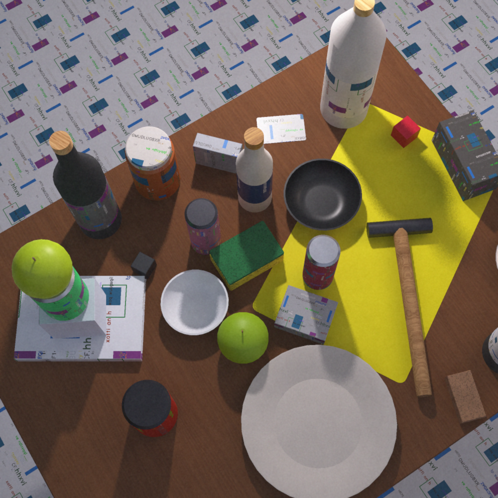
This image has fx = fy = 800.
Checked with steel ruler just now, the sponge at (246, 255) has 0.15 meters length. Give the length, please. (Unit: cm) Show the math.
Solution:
True size = 15.0 cm (your figure)
Answer: 15.0 cm
